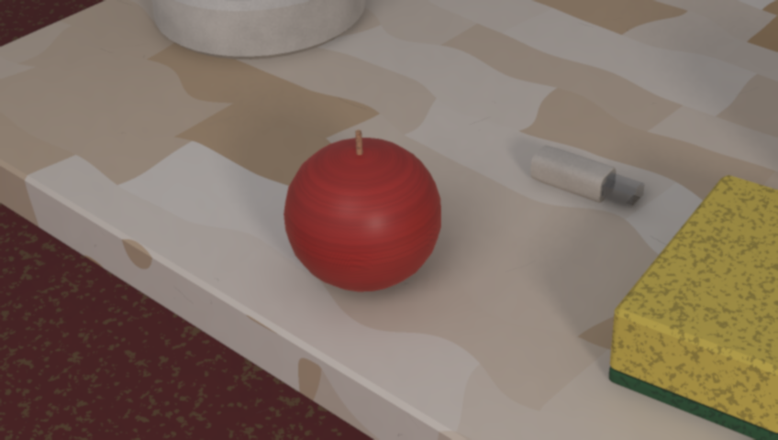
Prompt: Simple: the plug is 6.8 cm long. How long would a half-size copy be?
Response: 3.4 cm

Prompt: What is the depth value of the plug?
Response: 76 cm

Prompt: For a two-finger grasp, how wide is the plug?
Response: 2.2 cm

